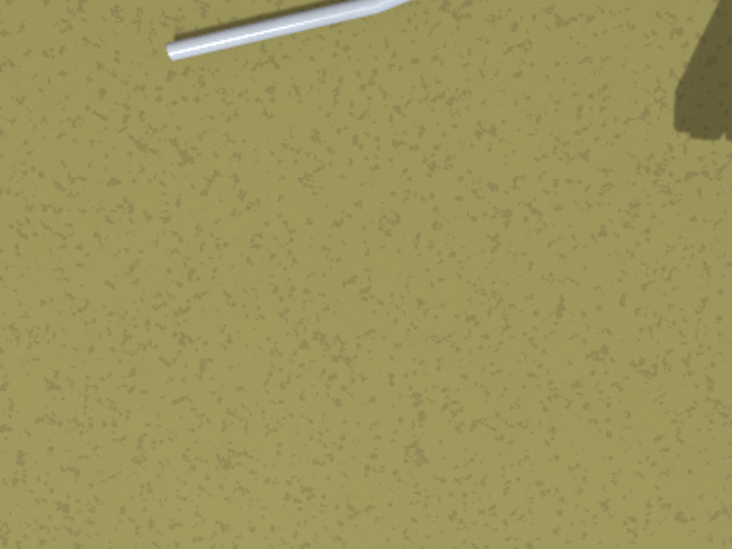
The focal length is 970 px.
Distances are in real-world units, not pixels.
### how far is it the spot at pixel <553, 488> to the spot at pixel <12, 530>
138 millimetres.

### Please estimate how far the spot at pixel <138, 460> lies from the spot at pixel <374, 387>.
63 millimetres.

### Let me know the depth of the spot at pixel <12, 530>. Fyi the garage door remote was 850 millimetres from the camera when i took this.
264 millimetres.

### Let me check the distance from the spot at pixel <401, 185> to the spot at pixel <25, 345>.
101 millimetres.

